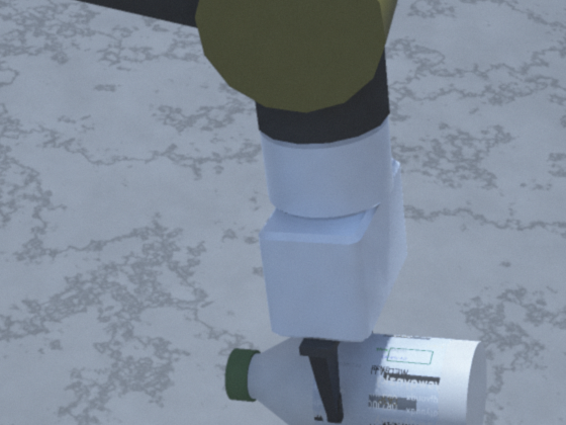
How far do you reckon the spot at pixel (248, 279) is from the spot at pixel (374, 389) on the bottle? 39.6 centimetres
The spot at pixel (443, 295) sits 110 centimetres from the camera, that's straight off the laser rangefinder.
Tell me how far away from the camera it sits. 110 centimetres
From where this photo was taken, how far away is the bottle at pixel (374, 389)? 71.4 centimetres
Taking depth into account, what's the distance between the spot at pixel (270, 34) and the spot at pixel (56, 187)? 62.1 centimetres
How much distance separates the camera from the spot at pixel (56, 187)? 119.2 centimetres
